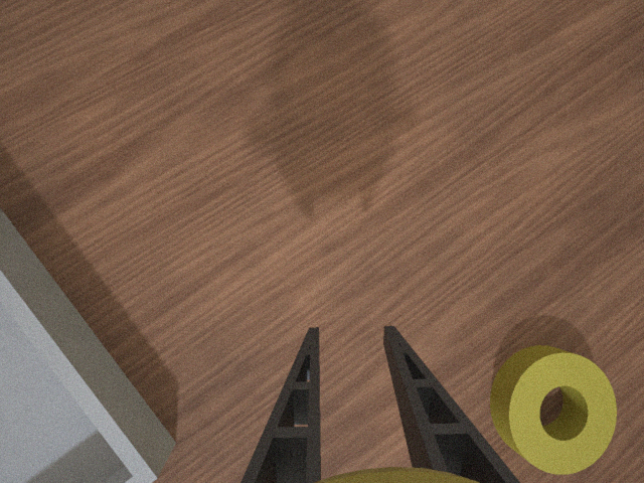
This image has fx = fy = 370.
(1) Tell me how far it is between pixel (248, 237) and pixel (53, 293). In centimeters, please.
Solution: 10.5cm
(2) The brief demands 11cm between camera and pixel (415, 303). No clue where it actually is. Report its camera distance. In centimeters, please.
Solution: 22.8cm
